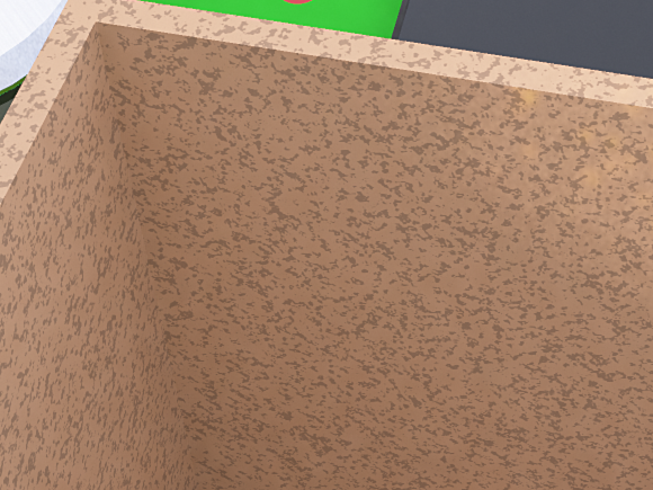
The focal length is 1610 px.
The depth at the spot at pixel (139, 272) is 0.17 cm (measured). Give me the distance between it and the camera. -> I think there's been a mix-up: it looks like 21.9 cm, not 0.17 cm.
